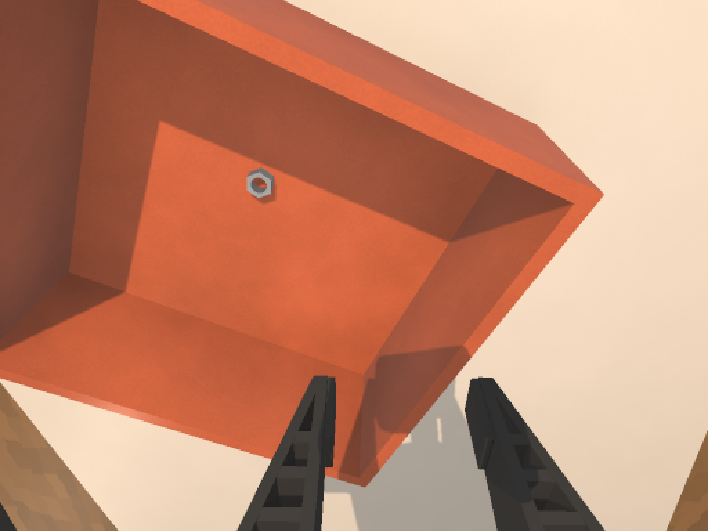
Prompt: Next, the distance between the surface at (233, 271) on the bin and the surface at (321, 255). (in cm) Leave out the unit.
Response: 4.2

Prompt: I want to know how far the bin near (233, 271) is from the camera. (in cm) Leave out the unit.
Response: 21.1

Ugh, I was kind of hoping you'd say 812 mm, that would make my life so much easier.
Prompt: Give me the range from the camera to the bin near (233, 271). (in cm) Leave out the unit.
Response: 21.1

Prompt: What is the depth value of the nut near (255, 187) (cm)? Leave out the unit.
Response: 18.5

